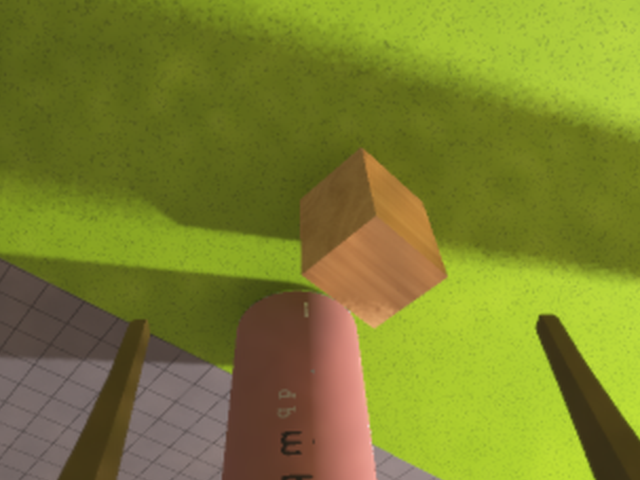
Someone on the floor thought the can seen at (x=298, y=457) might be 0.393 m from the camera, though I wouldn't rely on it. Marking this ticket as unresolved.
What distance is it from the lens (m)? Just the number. 0.187
